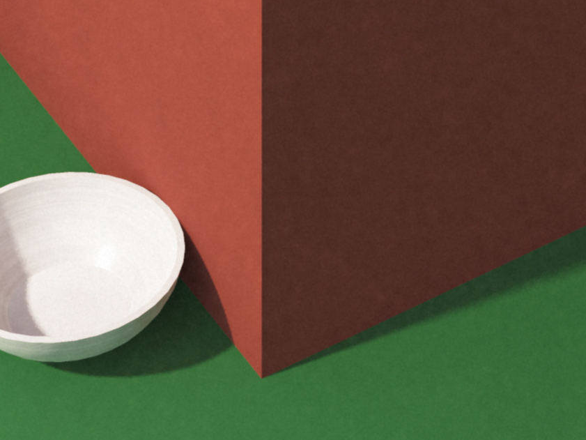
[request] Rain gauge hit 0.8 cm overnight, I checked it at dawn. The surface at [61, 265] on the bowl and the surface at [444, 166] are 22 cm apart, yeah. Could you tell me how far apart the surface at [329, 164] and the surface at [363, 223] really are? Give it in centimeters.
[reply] 5.1 centimeters
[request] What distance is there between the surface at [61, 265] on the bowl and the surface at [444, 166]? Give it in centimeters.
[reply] 22 centimeters
